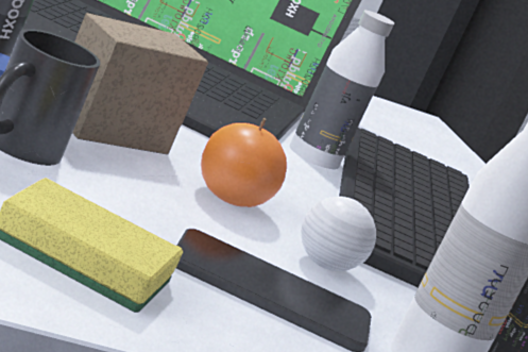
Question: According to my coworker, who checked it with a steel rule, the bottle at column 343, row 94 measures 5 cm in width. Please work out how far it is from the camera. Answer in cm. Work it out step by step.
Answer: Actual span = 5.0 cm (from the question)
Endpoints: (321, 77), (370, 100)
Apparent span = √((370 − 321)² + (100 − 77)²) = 54 px
Focal length ≈ 1370 px
Distance = focal length × actual span / apparent span = 1370 × 5.0 / 54 = 126.9 cm
